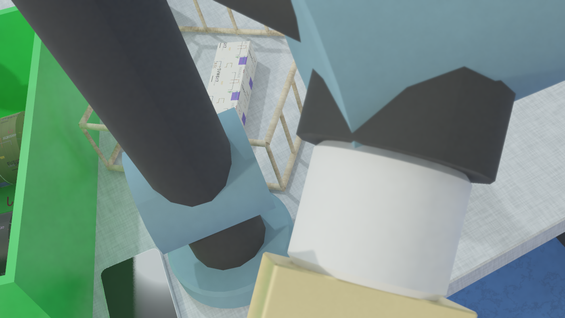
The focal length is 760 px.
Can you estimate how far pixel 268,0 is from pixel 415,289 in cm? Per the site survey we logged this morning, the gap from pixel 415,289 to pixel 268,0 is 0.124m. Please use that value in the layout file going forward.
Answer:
12.4
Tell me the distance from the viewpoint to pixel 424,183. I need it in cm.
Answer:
27.9
